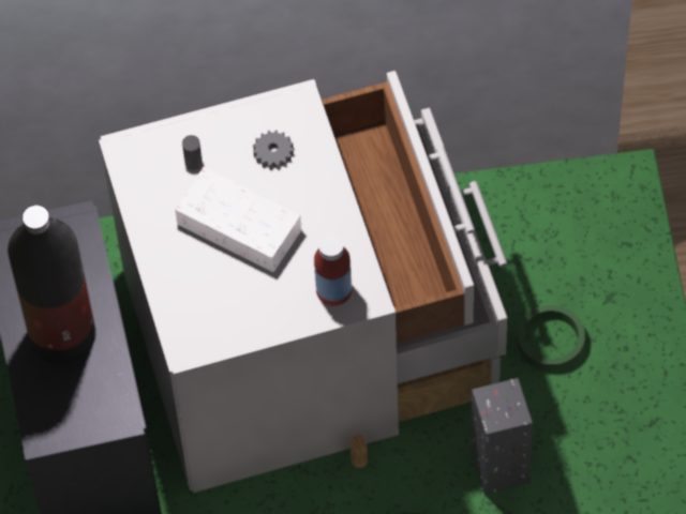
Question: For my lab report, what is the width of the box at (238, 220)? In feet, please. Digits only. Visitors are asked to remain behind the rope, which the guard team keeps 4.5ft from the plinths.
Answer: 0.3

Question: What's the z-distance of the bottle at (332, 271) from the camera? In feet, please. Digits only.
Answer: 12.9

